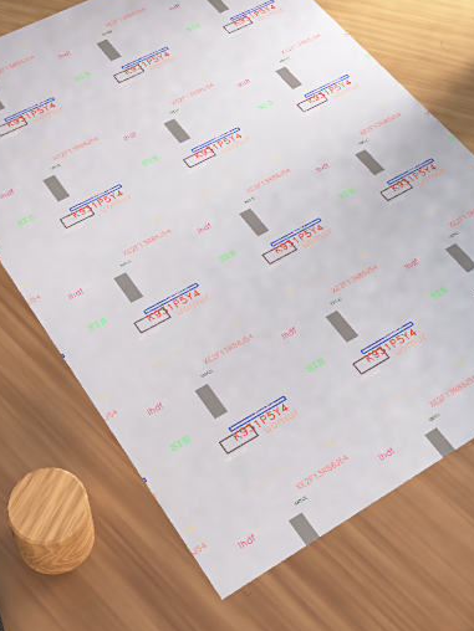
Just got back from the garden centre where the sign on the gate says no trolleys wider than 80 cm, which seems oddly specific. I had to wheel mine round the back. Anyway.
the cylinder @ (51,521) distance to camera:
37.6 cm
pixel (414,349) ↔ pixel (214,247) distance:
9.5 cm
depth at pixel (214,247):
47.6 cm
